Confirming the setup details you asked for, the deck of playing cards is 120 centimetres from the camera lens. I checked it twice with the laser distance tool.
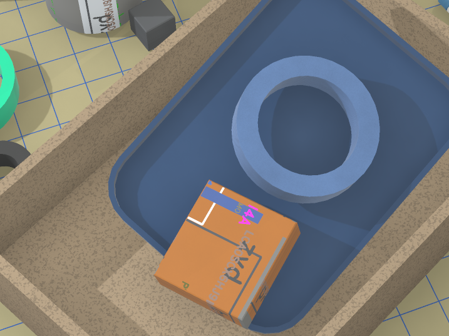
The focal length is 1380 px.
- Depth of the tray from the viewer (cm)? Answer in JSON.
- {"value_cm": 104.4}
